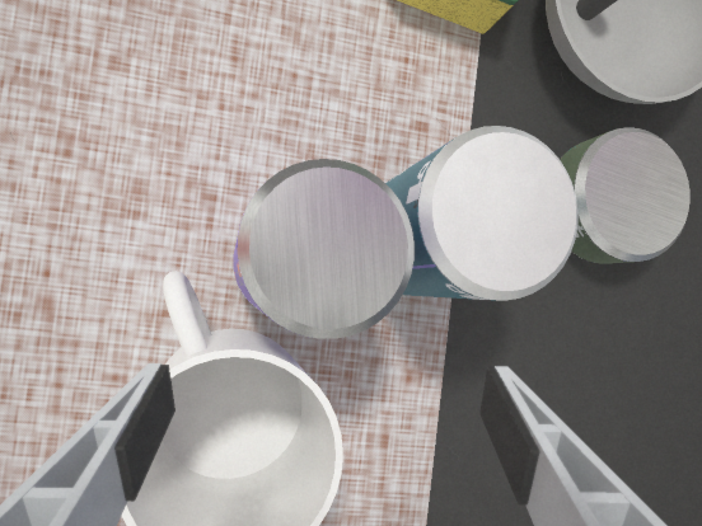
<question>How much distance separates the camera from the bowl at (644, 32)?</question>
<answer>36 centimeters</answer>
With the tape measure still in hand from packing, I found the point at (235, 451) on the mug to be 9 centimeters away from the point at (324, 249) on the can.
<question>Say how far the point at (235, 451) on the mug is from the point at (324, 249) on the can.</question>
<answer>9 centimeters</answer>
